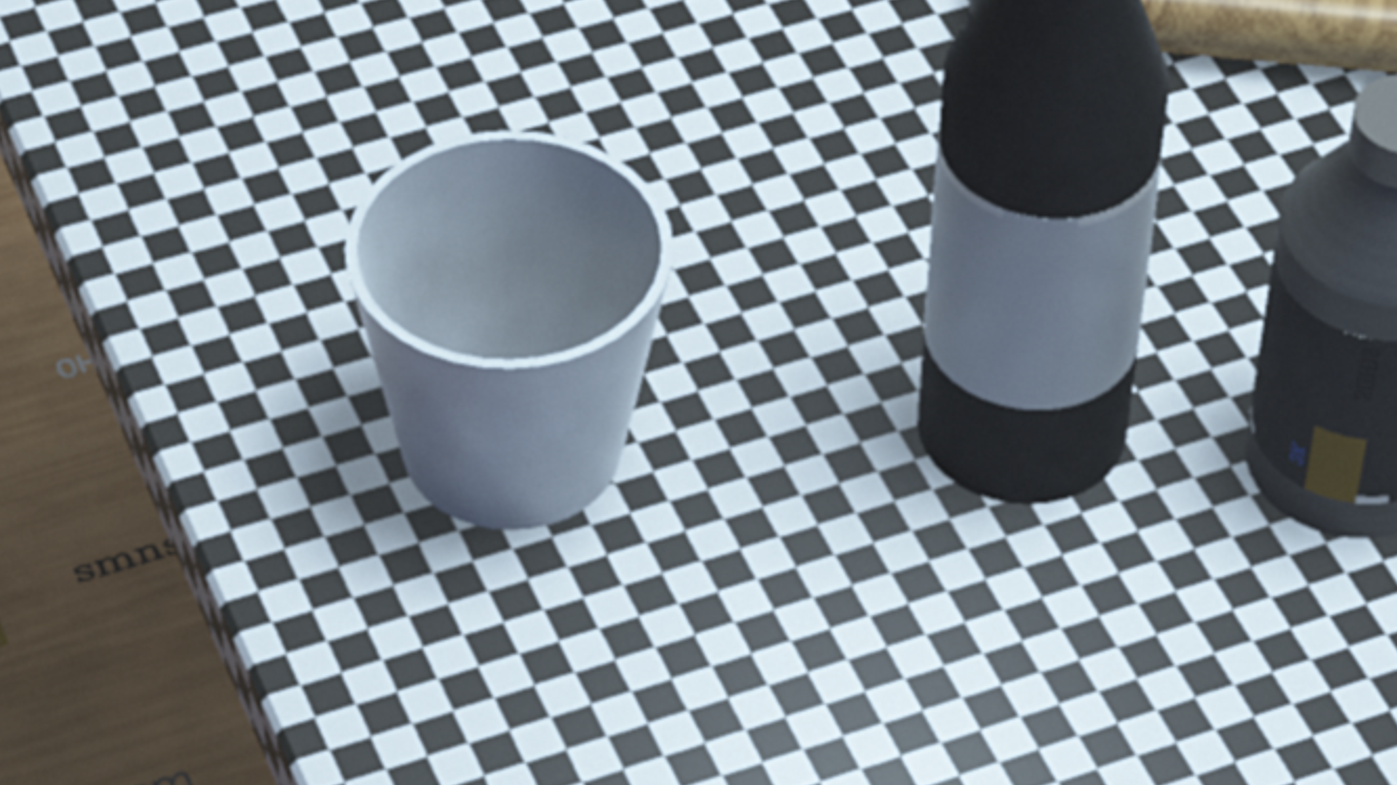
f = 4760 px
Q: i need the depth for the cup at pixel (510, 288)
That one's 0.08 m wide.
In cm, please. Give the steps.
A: Real size ≈ 8.0 cm (from the question)
Endpoints: (376, 368), (666, 282)
Size in the image = √((666 − 376)² + (368 − 282)²) = 302 px
Distance = focal length × real size ÷ size in the image = 4760 × 8.0 ÷ 302 = 126.1 cm
